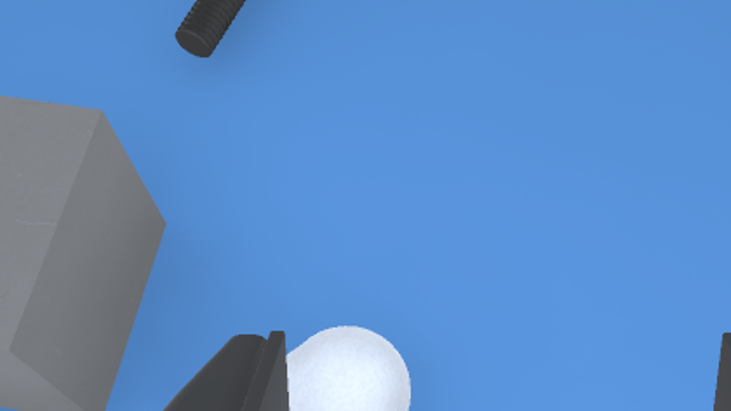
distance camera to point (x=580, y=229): 20.3 cm.
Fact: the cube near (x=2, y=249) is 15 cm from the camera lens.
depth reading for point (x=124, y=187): 17.6 cm.
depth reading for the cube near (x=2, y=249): 15 cm.
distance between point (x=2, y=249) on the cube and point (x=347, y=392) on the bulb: 6.1 cm.
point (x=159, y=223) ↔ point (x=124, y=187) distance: 2.2 cm.
